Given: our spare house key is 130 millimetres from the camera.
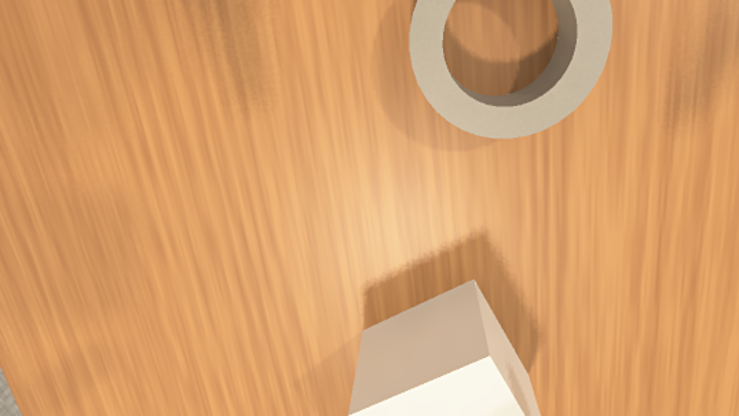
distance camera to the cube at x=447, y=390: 140 millimetres
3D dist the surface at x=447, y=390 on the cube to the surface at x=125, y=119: 122 millimetres
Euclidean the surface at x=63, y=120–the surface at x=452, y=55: 118 millimetres
